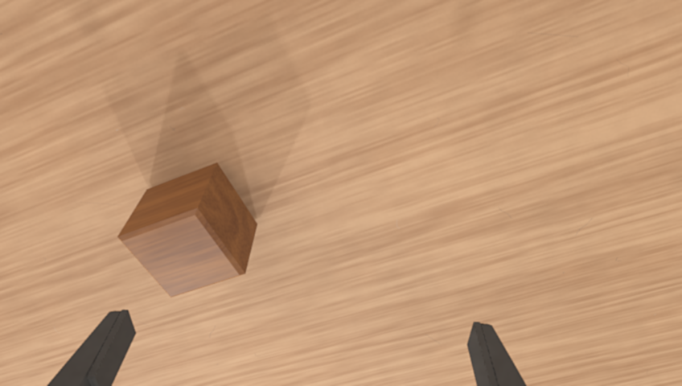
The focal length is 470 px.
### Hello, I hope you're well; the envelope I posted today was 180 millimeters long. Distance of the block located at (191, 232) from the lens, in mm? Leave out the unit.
144

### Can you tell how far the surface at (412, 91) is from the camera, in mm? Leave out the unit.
149

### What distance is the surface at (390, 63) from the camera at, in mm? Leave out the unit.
144

